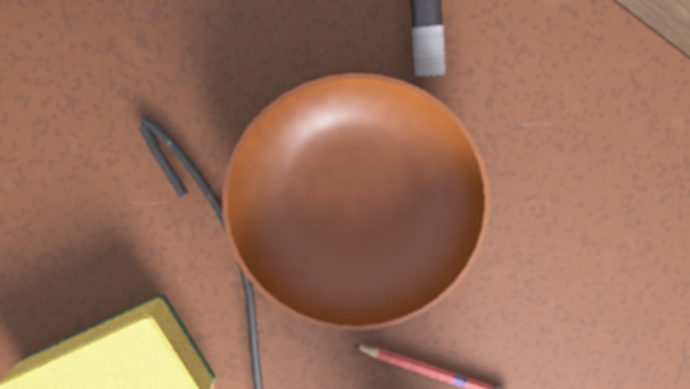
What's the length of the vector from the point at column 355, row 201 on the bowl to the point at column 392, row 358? 11.6 centimetres.
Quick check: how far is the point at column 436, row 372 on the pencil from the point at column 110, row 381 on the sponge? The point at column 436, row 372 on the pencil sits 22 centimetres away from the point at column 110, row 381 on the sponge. 22 centimetres.
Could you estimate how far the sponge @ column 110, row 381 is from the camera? 38.9 centimetres.
